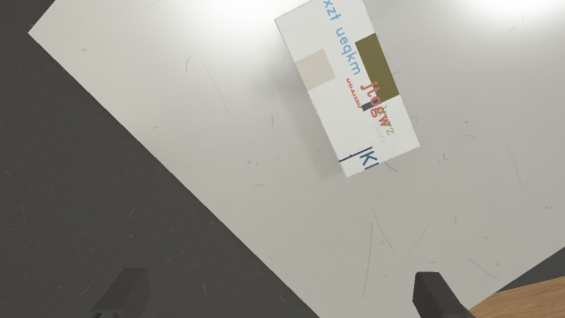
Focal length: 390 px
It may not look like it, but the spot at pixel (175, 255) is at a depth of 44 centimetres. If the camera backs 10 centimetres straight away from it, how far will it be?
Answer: 54 centimetres
